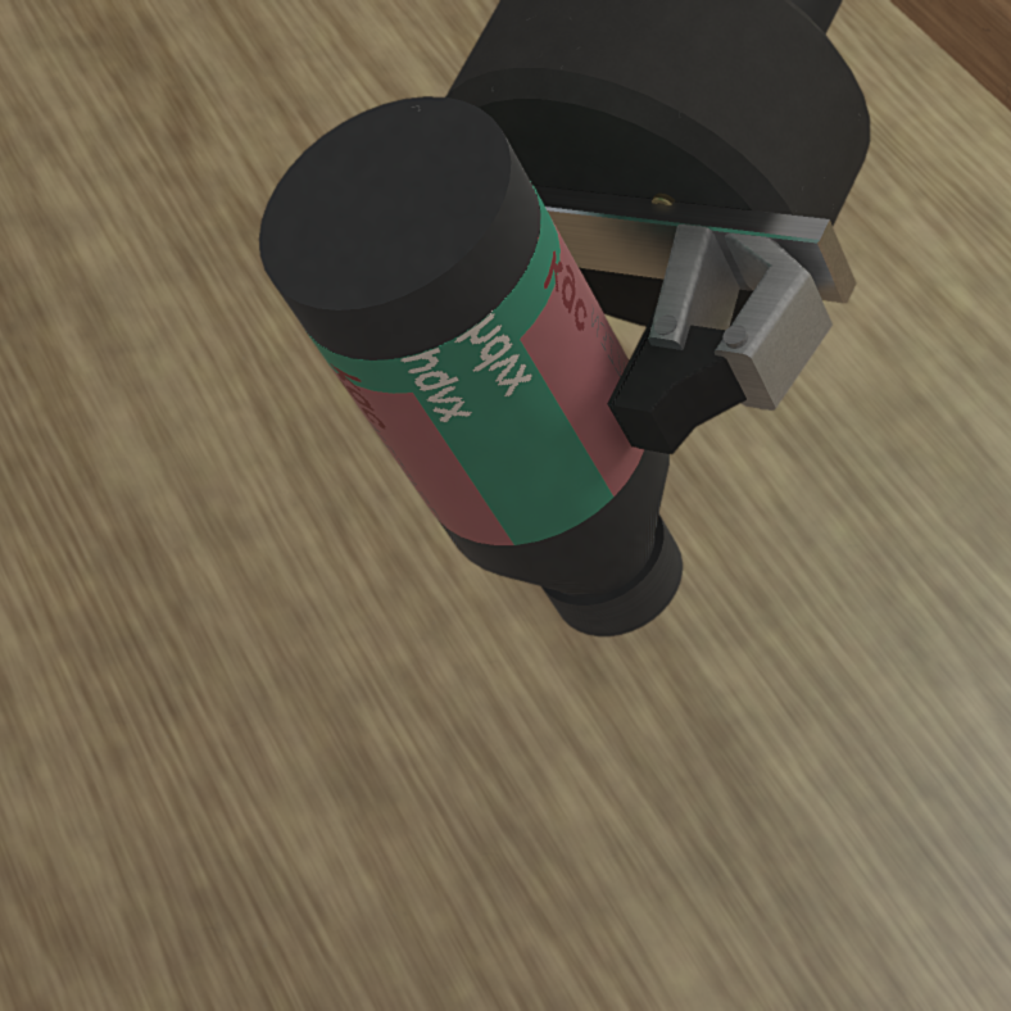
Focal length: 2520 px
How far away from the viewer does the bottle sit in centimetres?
46 centimetres.

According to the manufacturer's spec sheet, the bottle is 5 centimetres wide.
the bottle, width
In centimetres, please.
5 centimetres.

